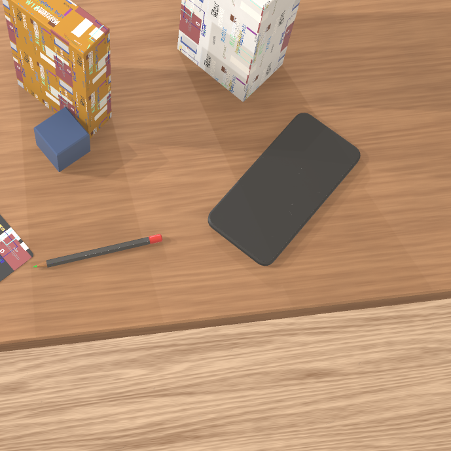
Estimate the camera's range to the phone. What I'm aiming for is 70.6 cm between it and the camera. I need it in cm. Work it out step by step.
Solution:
Real span ~ 7.7 cm
Opposite edges: (254, 162), (314, 213)
Apparent span = sqrt((314 - 254)**2 + (213 - 162)**2) = 79 px
Focal length ~ 1000 px
Distance = focal length * real span / apparent span = 1000 * 7.7 / 79 = 97.5 cm
